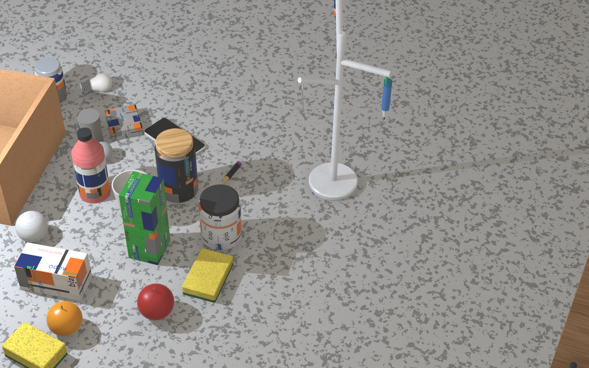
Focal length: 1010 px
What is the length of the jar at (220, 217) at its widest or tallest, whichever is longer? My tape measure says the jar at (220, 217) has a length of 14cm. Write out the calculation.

Actual size = 14.0 cm, as given
Answer: 14.0 cm
